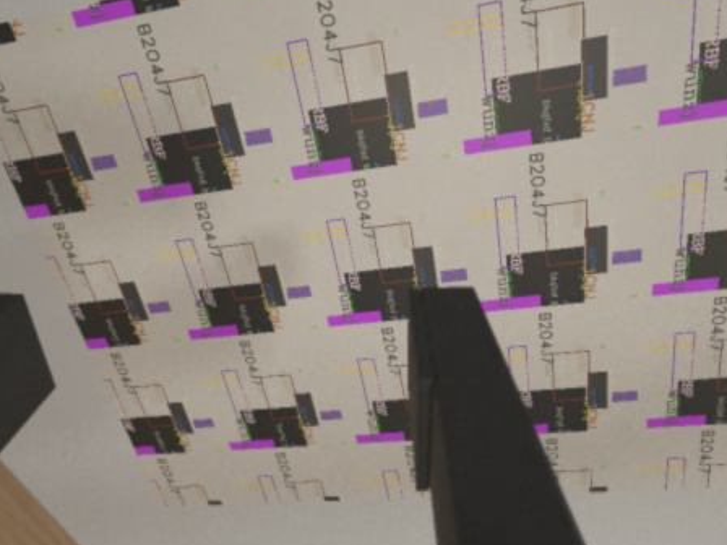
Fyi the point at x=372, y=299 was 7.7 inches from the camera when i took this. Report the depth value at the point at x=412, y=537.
Depth: 9.6 inches.
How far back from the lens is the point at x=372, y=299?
It's 7.7 inches away.
